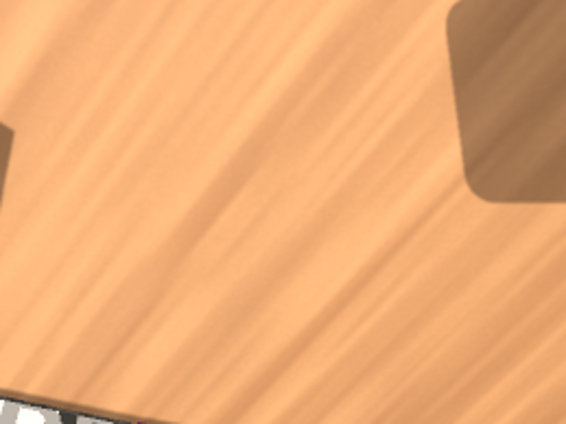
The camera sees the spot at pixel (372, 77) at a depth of 119 mm.
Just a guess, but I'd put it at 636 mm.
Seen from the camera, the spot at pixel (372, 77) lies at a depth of 119 mm.
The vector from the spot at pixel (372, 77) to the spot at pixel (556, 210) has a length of 33 mm.
